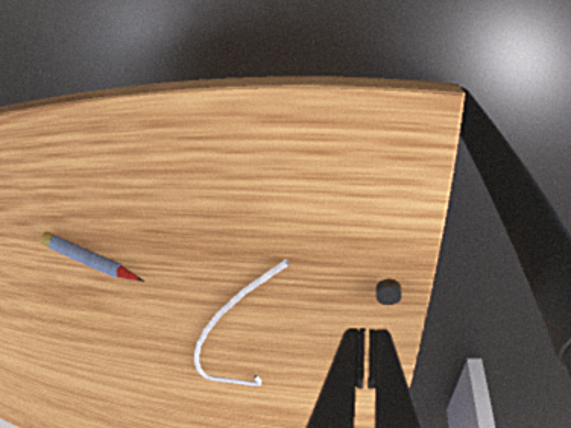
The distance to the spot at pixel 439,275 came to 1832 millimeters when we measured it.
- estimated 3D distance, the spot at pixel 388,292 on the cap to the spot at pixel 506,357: 2260 millimeters.
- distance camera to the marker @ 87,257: 488 millimeters.
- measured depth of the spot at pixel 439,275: 1832 millimeters.
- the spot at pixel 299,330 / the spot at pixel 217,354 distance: 154 millimeters.
